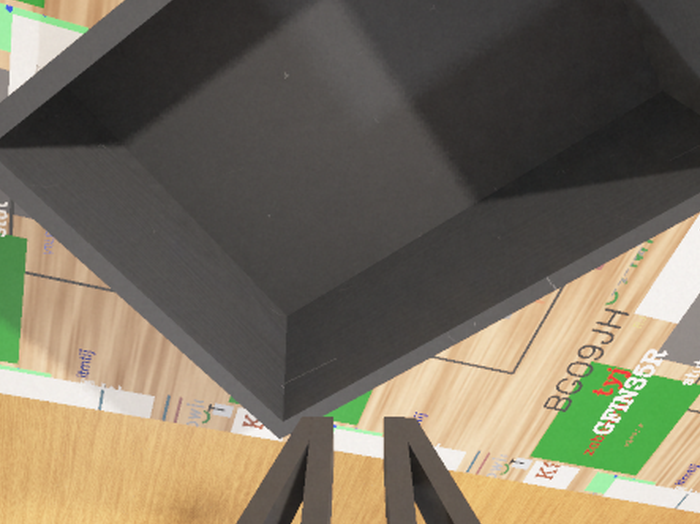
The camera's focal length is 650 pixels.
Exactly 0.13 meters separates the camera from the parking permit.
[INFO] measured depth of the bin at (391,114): 0.237 meters
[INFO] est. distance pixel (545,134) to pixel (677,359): 0.146 meters
